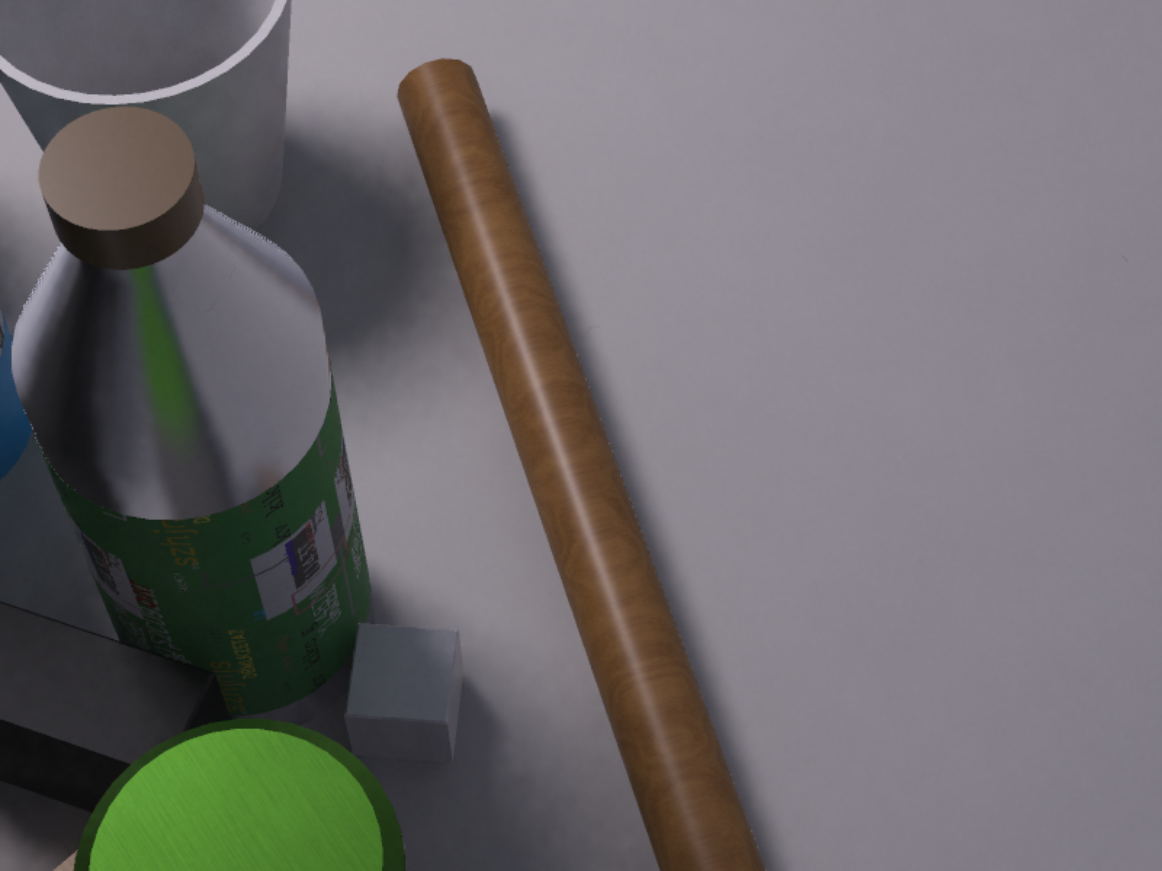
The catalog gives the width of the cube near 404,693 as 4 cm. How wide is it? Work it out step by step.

Actual size ~ 4.0 cm, as given
So the width is 4.0 cm.
